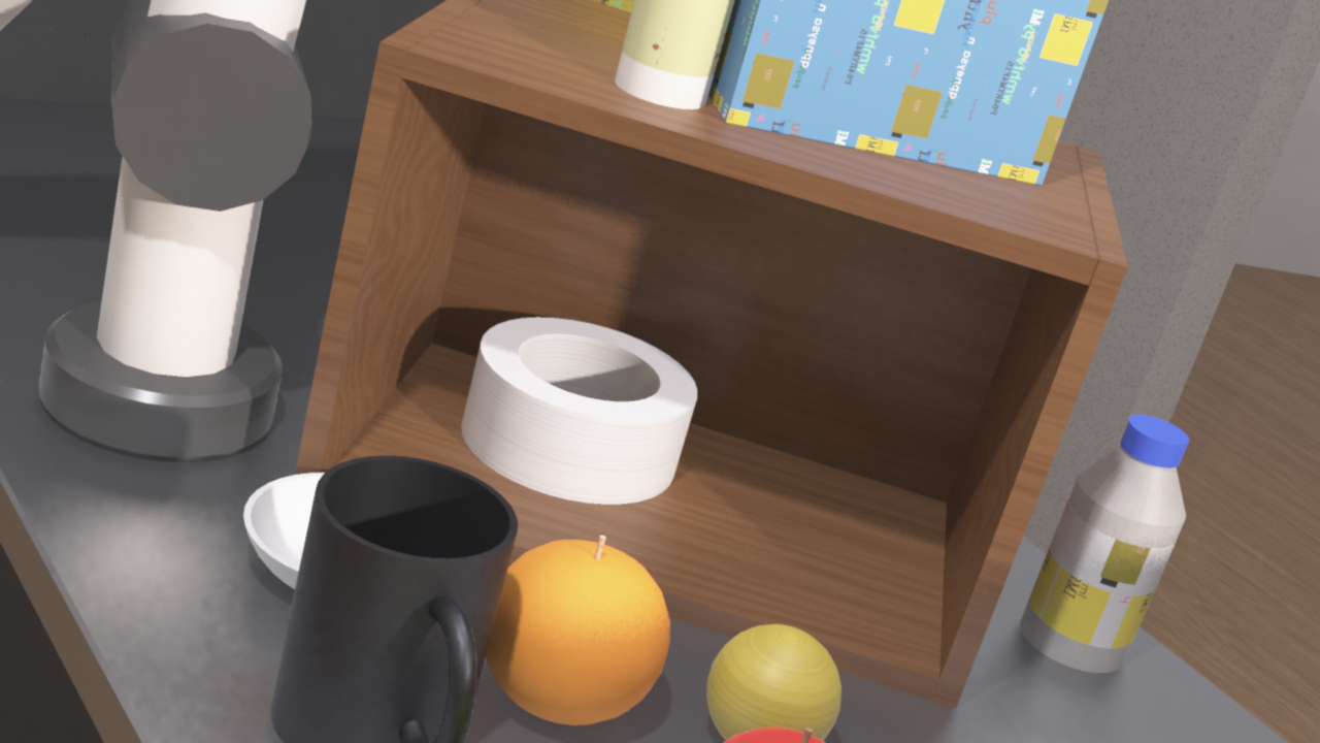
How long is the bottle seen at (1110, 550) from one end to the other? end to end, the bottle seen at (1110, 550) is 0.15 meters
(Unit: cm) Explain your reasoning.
True size = 15.0 cm (from the question)
No estimate is needed, so the answer is 15.0 cm.
